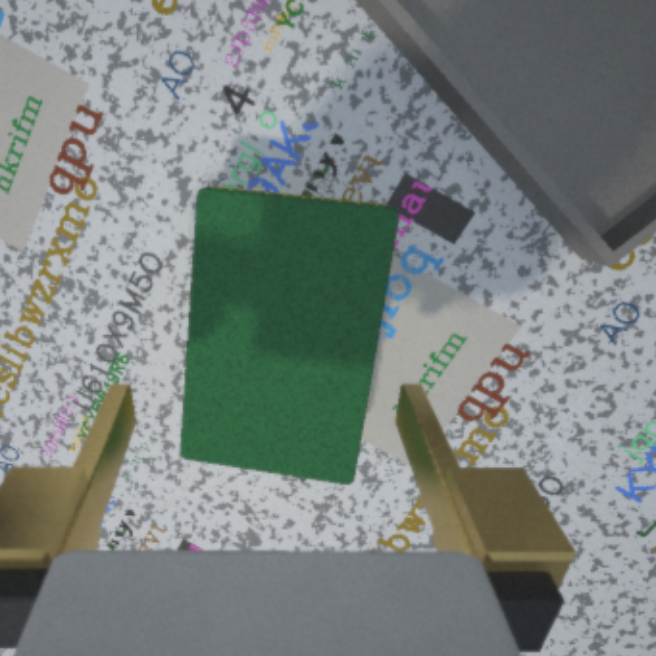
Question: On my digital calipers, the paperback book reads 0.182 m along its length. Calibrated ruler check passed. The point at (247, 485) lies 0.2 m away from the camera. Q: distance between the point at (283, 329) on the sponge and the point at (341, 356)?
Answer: About 0.02 m

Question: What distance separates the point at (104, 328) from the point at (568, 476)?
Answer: About 0.188 m

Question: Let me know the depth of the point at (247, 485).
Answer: 0.2 m

